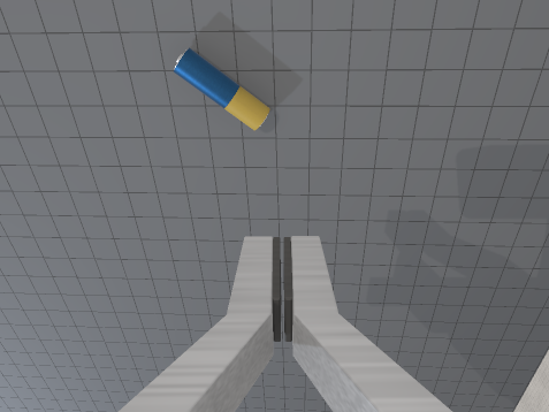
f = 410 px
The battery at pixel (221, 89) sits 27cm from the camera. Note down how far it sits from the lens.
27cm
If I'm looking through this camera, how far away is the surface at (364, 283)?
38.7cm
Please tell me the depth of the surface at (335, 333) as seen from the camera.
10.5cm
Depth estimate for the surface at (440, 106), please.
28.4cm
